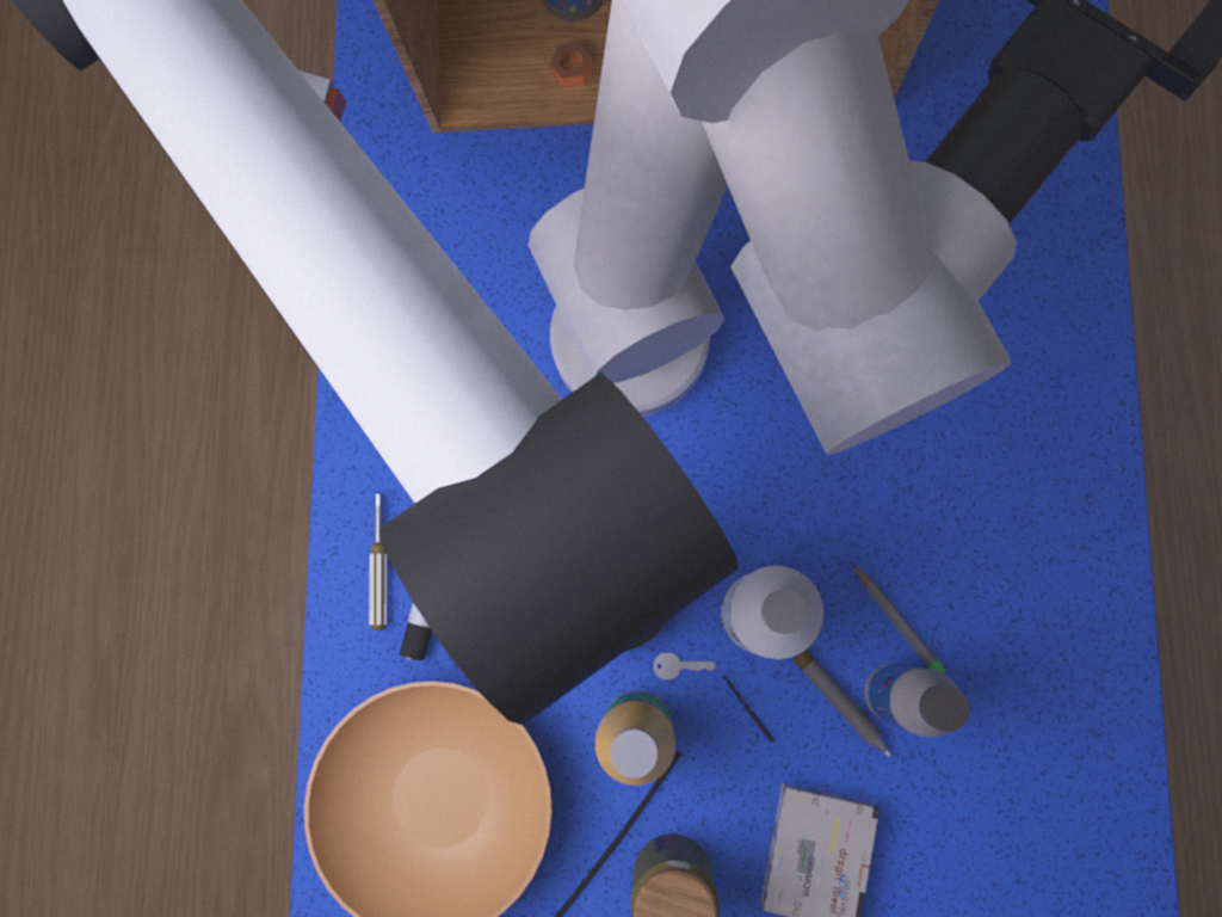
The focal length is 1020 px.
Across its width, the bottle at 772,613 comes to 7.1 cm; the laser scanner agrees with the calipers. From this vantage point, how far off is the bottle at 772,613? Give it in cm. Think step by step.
Physical size: about 7.1 cm (given)
Endpoints: (729, 635), (816, 592)
Apparent size = sqrt((816 - 729)^2 + (635 - 592)^2) = 97 px
Depth = focal length * physical size / apparent size = 1020 * 7.1 / 97 = 74.7 cm
